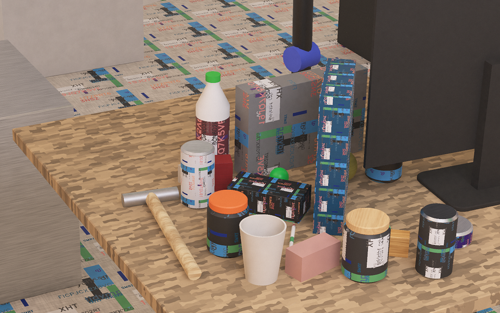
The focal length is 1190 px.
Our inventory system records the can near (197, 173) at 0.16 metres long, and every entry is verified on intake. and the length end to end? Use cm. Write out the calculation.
Real span = 16.0 cm (given)
No estimate is needed, so the answer is 16.0 cm.
